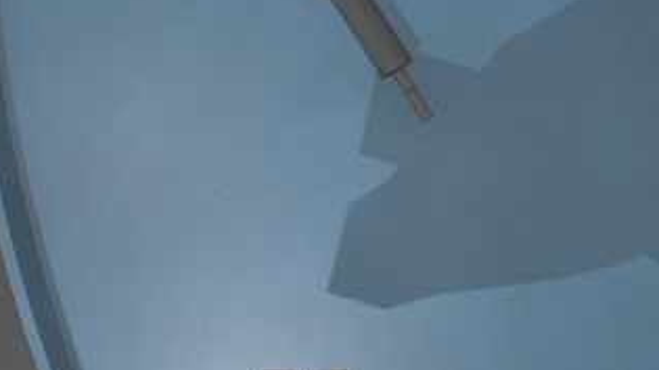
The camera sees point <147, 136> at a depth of 13.7 centimetres.
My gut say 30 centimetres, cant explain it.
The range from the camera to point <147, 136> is 13.7 centimetres.
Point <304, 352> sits 13.8 centimetres from the camera.
